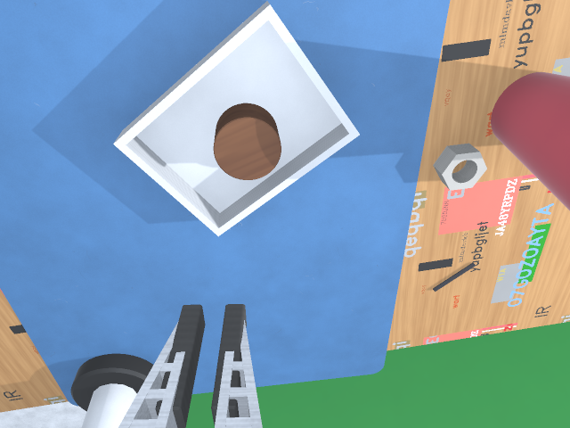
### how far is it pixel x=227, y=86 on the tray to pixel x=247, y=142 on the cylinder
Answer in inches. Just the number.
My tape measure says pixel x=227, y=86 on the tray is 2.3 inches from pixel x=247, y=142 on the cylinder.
2.3

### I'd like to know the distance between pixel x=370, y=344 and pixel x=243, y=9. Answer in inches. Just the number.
19.2

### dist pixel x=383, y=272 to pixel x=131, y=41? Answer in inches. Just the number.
15.3

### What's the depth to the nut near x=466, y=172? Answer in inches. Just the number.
16.8

